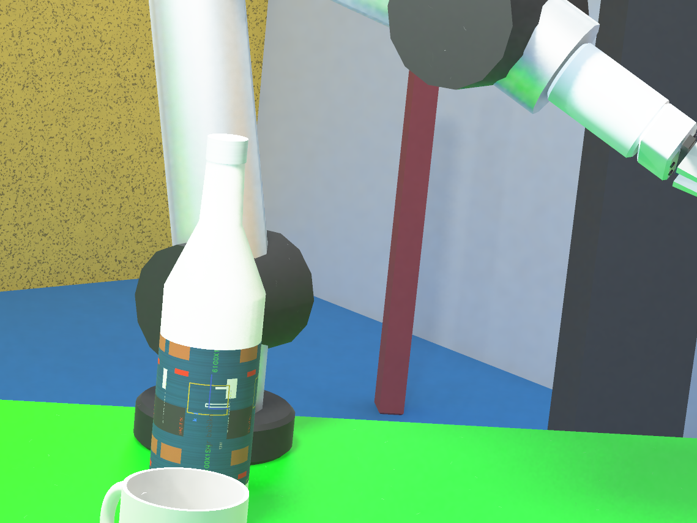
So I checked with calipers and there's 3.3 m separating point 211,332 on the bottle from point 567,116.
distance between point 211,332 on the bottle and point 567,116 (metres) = 3.3
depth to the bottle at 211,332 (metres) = 1.73
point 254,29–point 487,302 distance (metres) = 1.11
